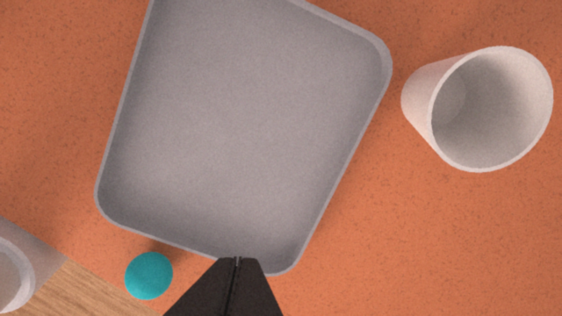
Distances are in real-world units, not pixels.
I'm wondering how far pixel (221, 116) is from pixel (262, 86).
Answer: 44 mm
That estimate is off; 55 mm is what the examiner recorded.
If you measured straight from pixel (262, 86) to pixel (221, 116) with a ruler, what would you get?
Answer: 55 mm
